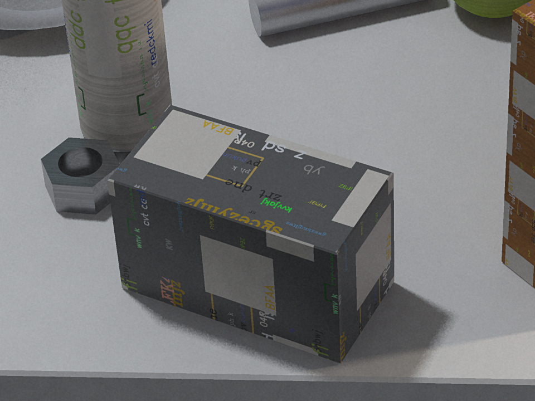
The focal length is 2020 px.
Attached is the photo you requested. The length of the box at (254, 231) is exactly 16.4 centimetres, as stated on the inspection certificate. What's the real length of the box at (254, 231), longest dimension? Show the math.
Physical size = 16.4 cm, as given
Answer: 16.4 cm
